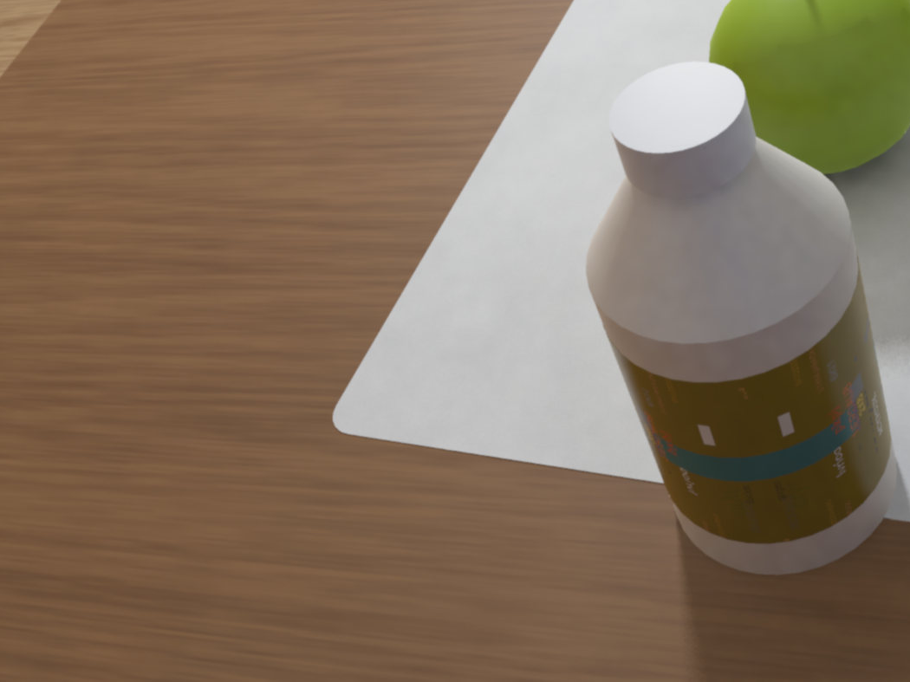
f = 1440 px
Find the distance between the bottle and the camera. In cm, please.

Around 31.6 cm

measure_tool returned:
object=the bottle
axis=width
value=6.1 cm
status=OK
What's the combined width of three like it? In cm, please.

18.3 cm

